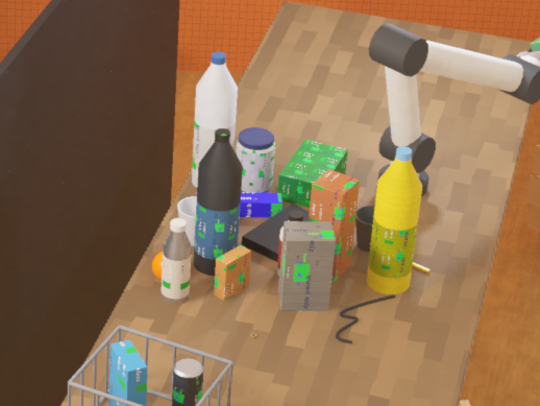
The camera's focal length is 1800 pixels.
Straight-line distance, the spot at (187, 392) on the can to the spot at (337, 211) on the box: 0.59 metres.
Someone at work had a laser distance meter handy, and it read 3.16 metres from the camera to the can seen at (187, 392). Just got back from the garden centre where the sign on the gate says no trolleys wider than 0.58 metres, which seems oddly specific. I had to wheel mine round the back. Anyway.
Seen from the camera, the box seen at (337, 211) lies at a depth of 3.57 metres.
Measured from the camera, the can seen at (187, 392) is 3.16 metres away.
